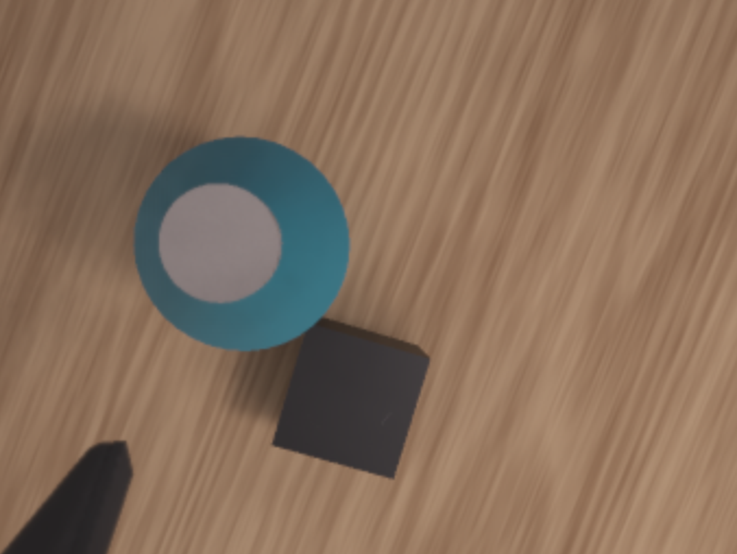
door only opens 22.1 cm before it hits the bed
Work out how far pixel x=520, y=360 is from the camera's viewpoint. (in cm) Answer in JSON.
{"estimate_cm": 43.2}
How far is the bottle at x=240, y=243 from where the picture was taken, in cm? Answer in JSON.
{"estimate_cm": 22.7}
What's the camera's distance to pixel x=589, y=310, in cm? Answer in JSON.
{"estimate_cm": 43.2}
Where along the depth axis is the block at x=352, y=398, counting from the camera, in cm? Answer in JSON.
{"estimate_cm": 37.4}
